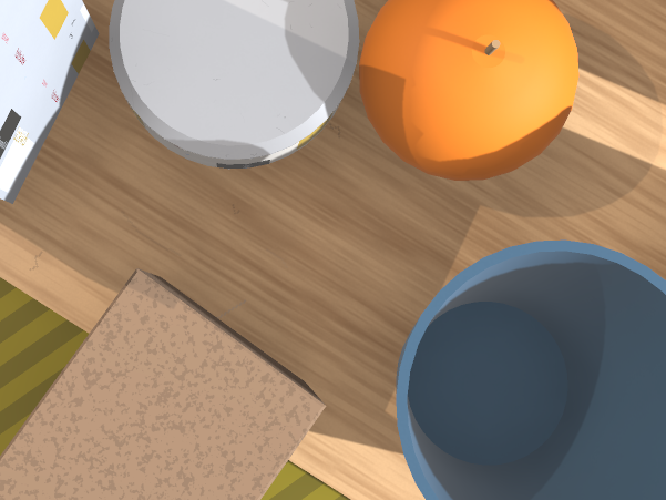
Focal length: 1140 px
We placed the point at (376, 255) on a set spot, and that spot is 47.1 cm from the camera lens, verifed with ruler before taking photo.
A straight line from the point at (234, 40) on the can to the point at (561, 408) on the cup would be 19.6 cm long.
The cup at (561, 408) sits 47 cm from the camera.
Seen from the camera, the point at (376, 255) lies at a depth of 47.1 cm.
